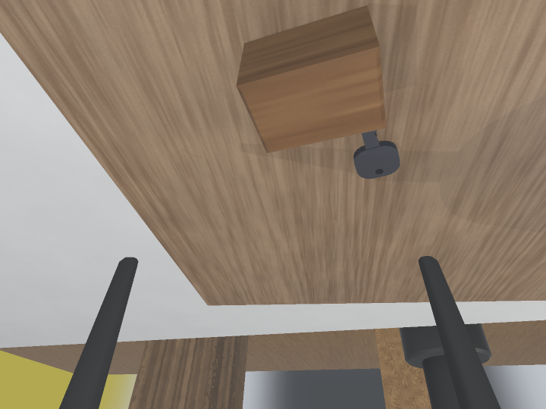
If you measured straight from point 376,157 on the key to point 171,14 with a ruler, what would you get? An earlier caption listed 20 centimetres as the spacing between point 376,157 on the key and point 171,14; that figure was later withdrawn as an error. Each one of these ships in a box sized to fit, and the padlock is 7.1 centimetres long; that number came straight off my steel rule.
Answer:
About 10.6 centimetres.
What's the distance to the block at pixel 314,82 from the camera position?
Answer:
About 10.3 centimetres.
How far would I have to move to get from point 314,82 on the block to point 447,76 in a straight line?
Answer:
About 6.4 centimetres.
